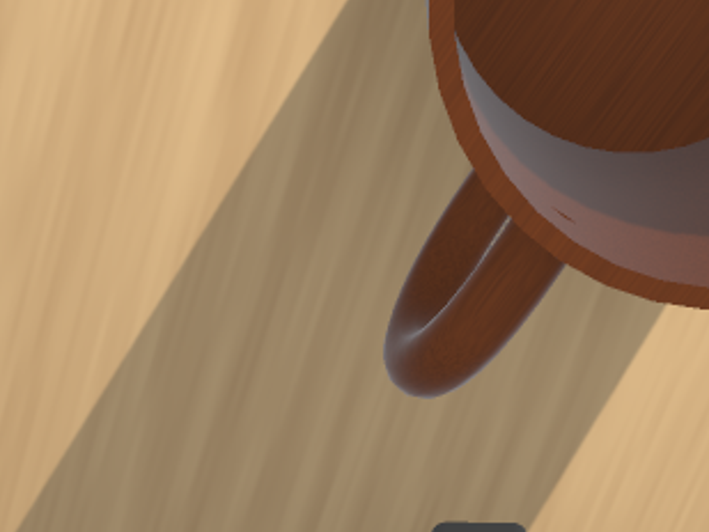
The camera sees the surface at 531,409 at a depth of 249 mm.
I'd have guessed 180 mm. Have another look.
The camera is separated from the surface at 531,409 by 249 mm.
